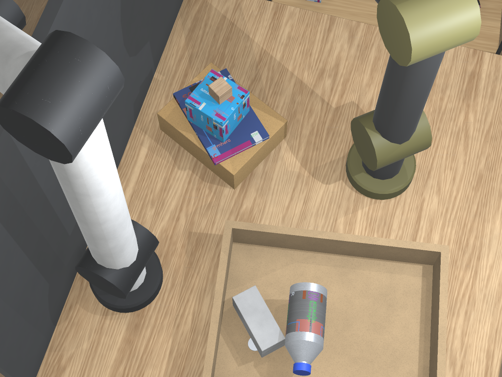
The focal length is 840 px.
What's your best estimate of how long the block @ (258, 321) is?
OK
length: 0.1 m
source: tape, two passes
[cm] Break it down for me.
True size ≈ 10.0 cm (as stated)
So the length is 10.0 cm.
